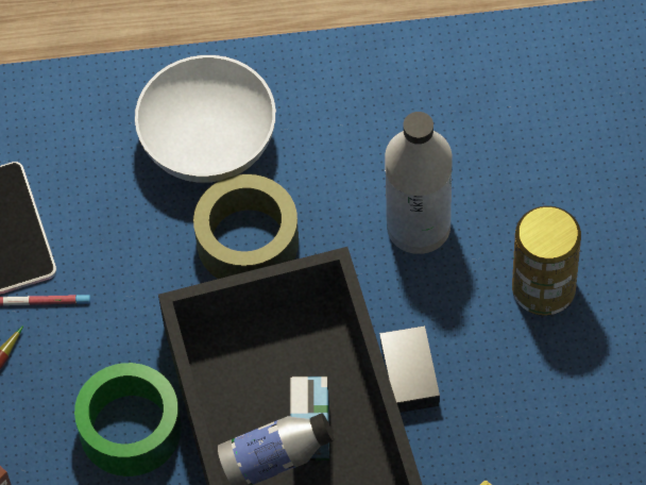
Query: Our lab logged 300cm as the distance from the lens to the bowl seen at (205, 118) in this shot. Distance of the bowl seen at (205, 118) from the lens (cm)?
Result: 300cm
